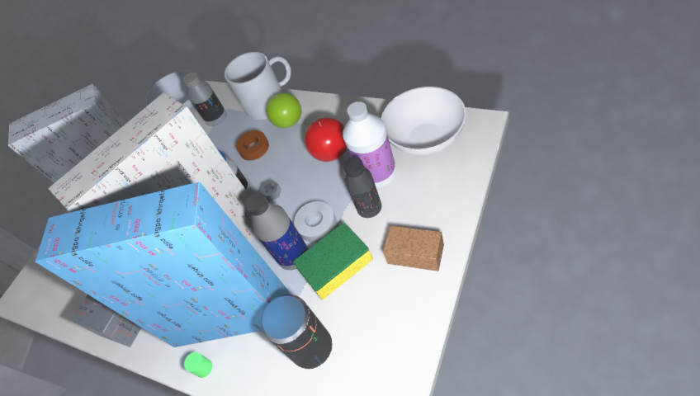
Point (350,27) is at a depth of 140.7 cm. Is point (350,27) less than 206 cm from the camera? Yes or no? Yes.
